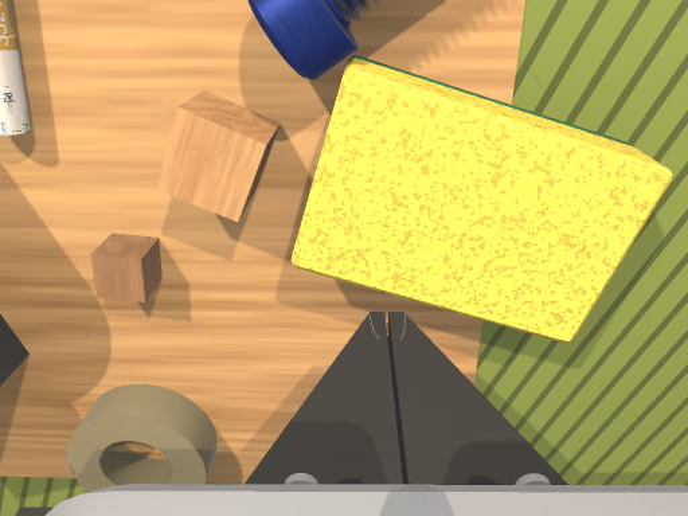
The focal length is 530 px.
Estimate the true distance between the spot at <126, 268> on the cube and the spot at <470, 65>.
approx. 13.3 cm

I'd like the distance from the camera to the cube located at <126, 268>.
approx. 18.5 cm

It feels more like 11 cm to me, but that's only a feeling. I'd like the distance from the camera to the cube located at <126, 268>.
approx. 18.5 cm

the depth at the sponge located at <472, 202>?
approx. 15.4 cm

